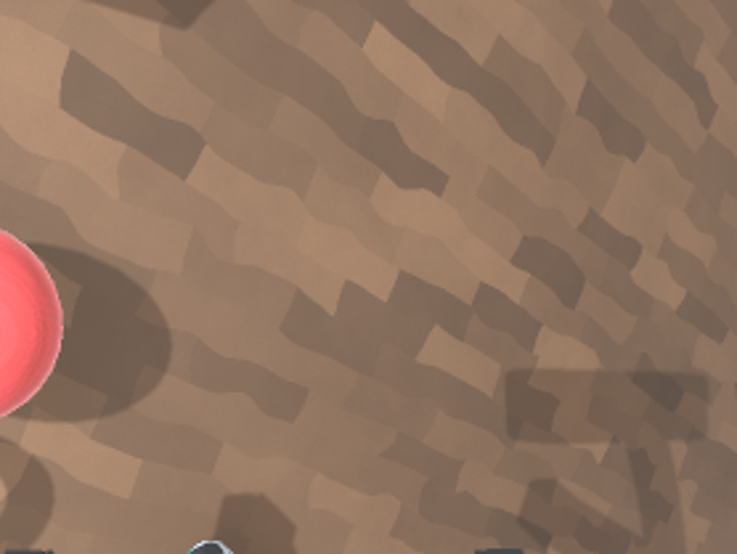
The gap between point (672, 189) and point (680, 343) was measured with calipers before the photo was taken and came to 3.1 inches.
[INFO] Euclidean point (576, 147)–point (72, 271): 8.9 inches
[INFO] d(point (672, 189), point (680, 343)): 3.1 inches
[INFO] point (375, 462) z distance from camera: 10.7 inches
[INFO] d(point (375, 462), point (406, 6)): 6.6 inches
